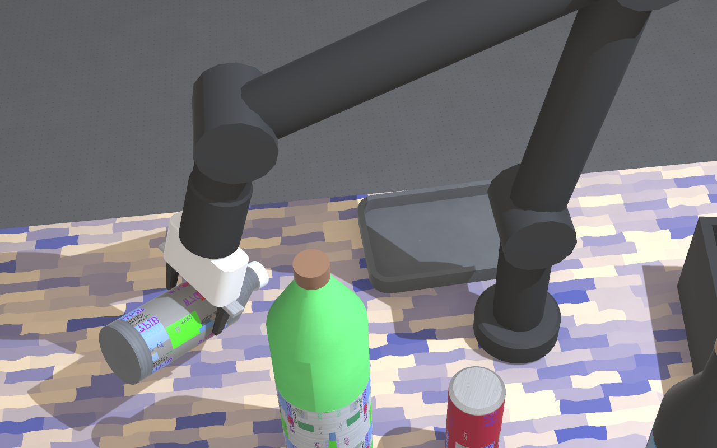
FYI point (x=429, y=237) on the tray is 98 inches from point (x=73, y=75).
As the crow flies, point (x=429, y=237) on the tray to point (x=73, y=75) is 98 inches.
